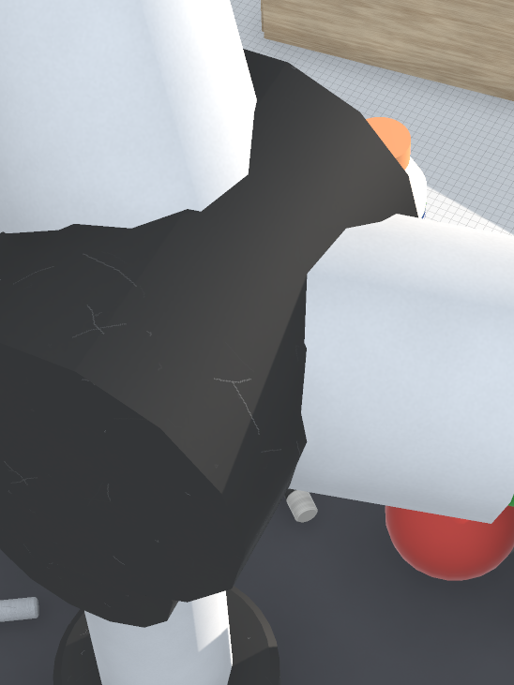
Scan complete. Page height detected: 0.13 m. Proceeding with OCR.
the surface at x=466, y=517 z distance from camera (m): 0.32
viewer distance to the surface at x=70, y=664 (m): 0.72
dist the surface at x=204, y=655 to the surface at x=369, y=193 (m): 0.38
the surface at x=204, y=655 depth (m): 0.66
